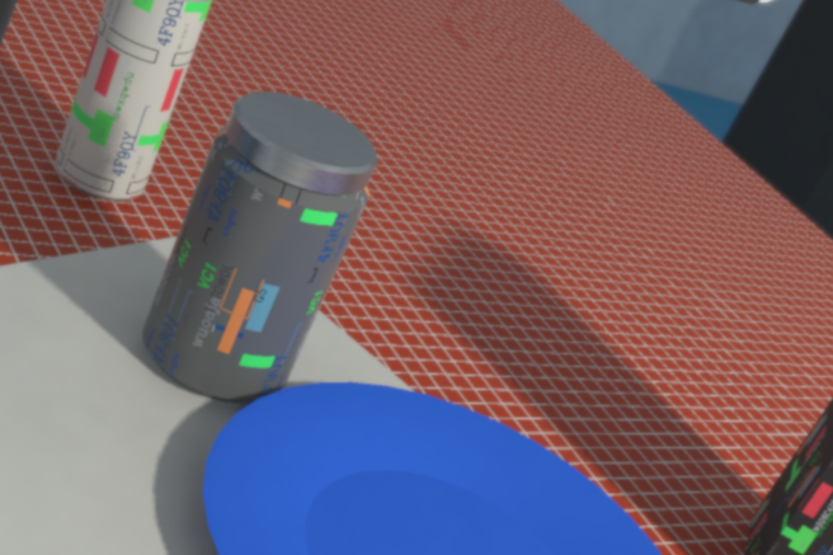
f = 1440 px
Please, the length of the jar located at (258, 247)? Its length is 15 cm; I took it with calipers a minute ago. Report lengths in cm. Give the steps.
Physical size ≈ 15.0 cm (from the question)
There's nothing to calculate: the length is 15.0 cm.
